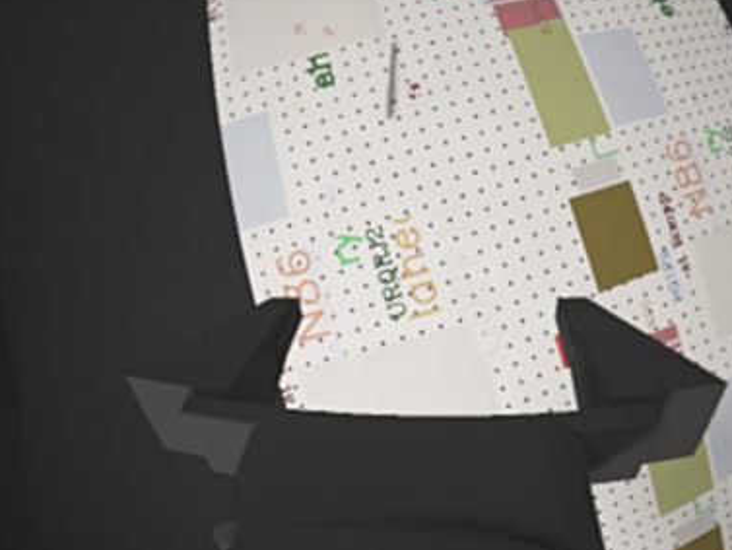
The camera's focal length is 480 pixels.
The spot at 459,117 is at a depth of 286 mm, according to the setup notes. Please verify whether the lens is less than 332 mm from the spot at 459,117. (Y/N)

Y

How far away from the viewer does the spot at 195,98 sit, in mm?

852 mm

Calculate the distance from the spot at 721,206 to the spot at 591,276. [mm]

116 mm

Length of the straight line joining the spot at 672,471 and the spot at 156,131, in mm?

951 mm

